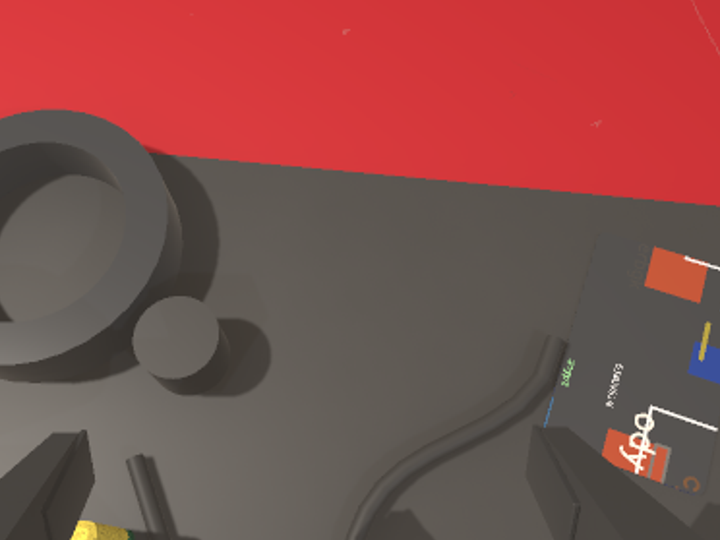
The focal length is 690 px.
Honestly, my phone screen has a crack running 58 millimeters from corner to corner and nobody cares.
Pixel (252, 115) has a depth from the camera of 305 millimeters.
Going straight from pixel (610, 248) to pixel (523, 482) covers 96 millimeters.
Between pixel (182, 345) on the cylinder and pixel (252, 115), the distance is 119 millimeters.
